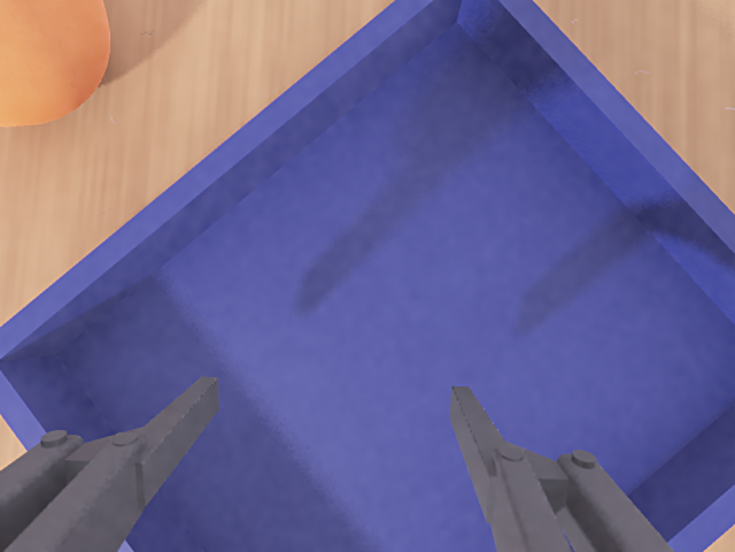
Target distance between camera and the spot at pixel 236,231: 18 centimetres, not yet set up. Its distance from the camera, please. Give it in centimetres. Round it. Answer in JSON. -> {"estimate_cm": 15}
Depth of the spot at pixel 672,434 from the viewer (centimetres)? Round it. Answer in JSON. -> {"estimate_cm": 14}
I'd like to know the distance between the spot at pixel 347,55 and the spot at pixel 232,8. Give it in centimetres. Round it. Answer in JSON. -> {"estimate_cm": 6}
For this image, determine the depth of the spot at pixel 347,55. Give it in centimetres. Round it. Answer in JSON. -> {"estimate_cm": 13}
